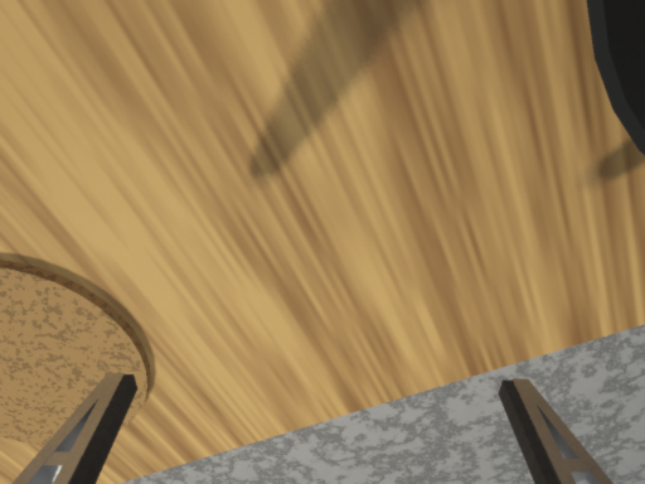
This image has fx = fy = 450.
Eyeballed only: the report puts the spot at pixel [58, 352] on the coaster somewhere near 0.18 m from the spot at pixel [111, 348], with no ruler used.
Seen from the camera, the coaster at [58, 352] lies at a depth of 0.16 m.
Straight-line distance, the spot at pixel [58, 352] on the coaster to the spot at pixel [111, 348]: 0.02 m.
